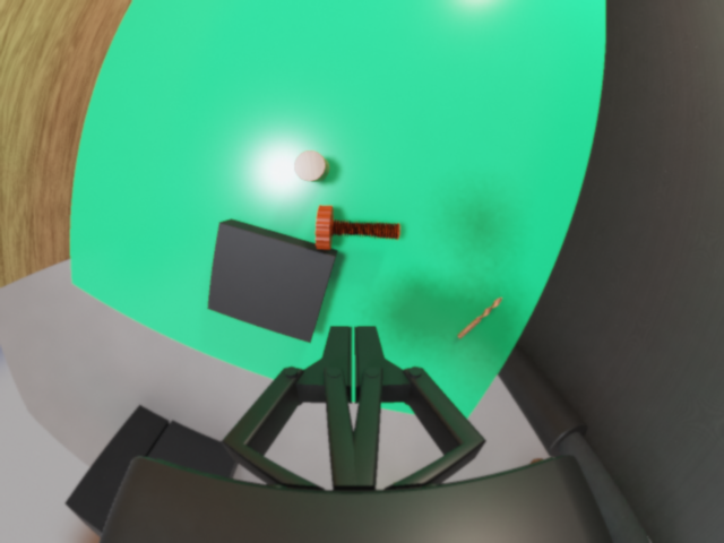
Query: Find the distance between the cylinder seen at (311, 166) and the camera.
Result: 212 mm
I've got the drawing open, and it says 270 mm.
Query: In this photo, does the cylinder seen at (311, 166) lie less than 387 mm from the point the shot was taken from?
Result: yep
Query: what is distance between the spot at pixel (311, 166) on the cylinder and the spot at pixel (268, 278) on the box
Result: 133 mm
